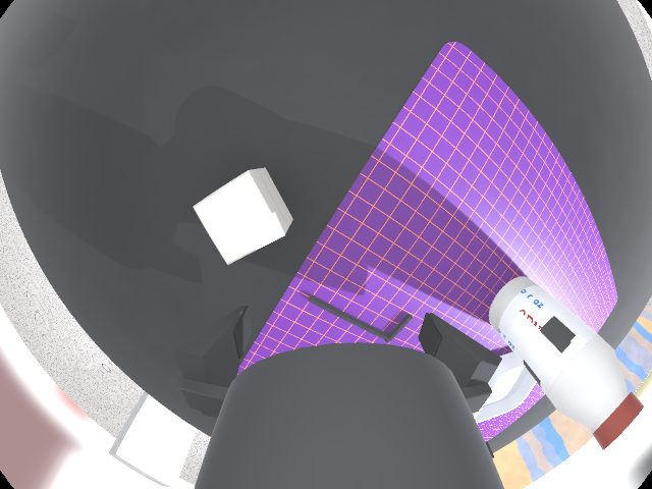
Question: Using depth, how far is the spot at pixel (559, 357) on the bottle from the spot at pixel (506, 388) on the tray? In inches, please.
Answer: Roughly 6.4 inches.

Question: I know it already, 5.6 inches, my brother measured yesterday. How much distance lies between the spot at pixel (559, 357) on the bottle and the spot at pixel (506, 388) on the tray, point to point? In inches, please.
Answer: 5.6 inches

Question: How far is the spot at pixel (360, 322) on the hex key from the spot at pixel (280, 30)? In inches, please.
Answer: Straight line: 6 inches.

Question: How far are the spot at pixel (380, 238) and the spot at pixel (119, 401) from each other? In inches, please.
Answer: Straight line: 92 inches.

